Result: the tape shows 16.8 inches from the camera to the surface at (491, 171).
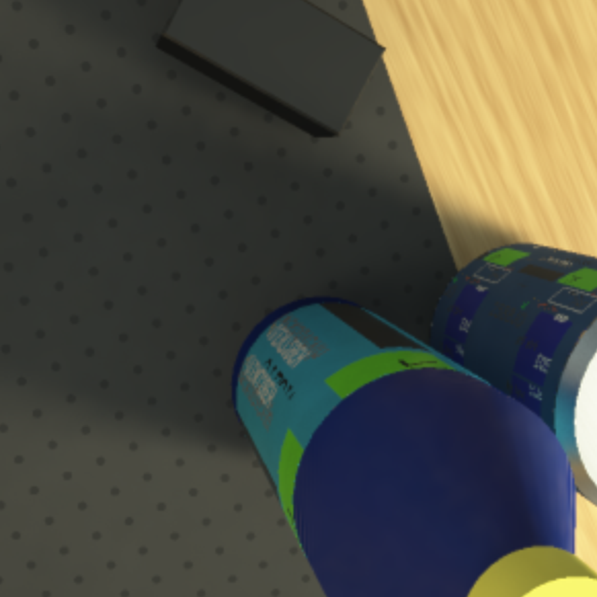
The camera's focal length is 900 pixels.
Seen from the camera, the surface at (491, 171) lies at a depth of 16.8 inches.
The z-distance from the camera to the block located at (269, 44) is 13.7 inches.
